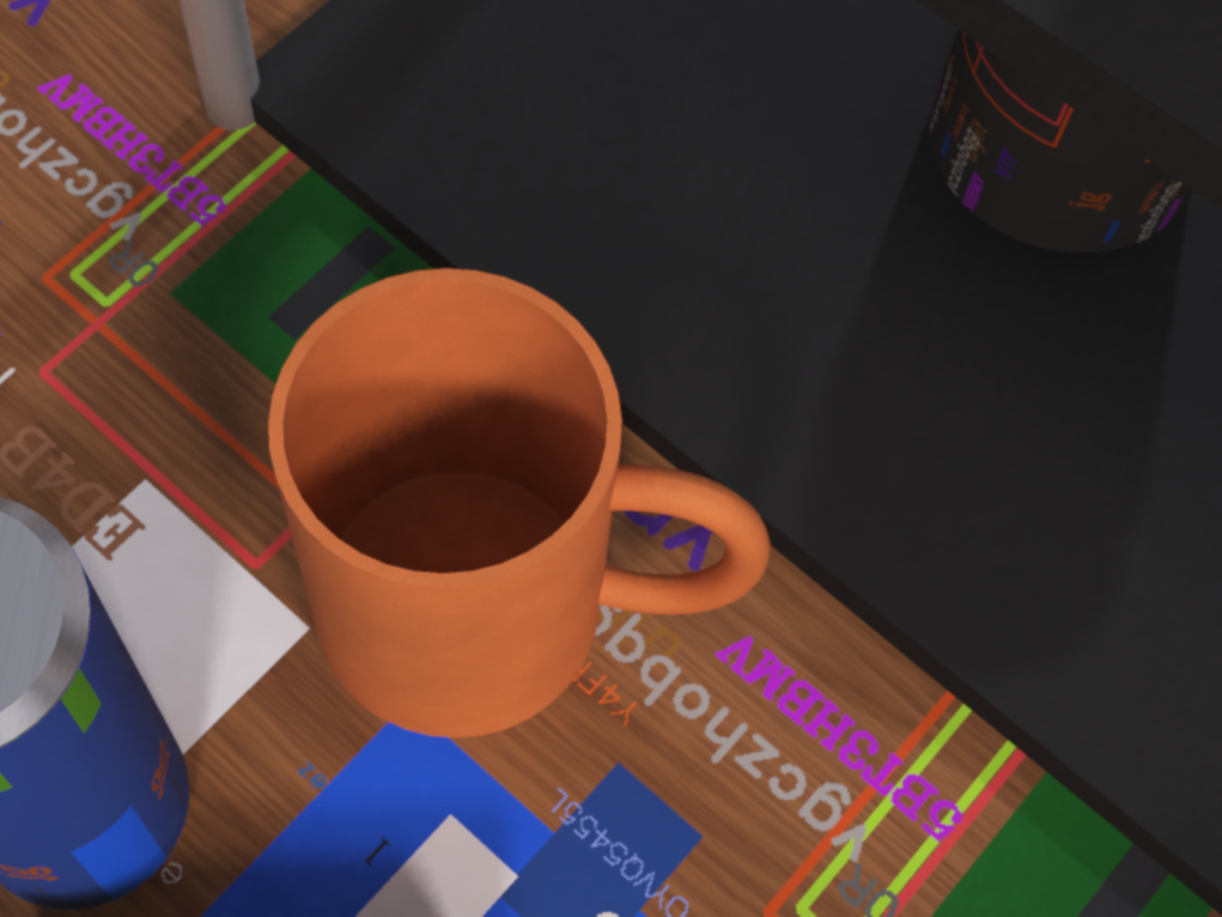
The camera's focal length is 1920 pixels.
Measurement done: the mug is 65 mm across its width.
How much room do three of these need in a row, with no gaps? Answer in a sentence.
That would be 195 mm.
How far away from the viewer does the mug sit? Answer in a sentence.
Along the camera's viewing axis, the mug is 402 mm out.
